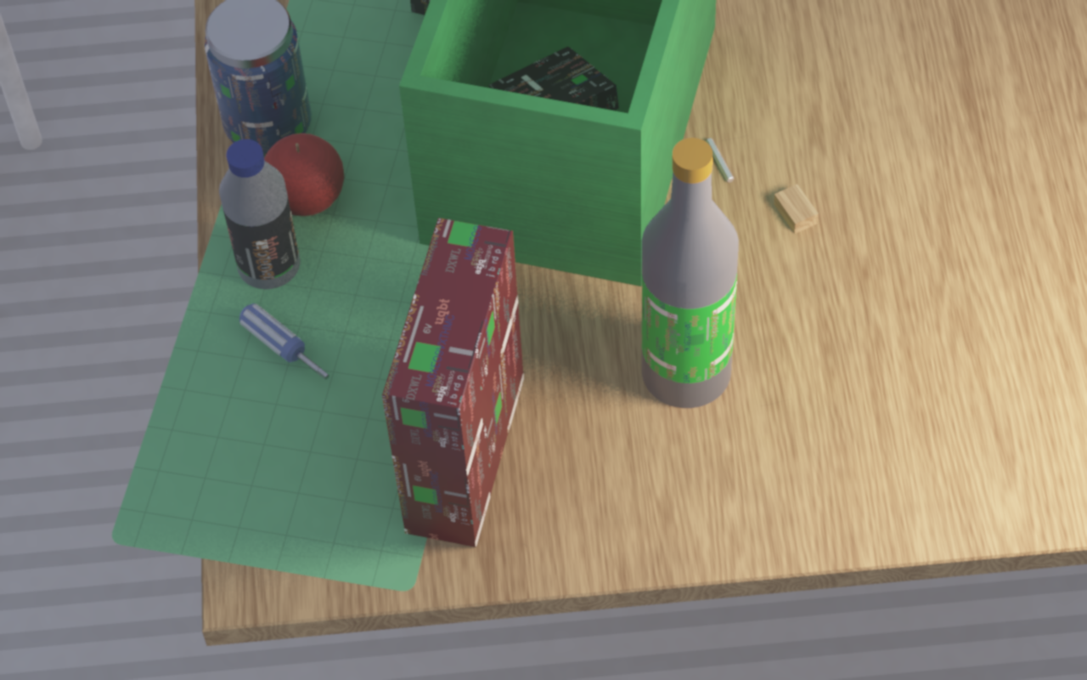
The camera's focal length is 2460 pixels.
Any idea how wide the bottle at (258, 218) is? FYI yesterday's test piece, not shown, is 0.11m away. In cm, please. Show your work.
Depth: about 207.2 cm
Edge pixels: (226, 220), (289, 207)
Size in the image = sqrt((289 - 226)^2 + (220 - 207)^2) = 64 px
Real size = depth * size in the image / focal length = 207.2 * 64 / 2460 = 5.4 cm
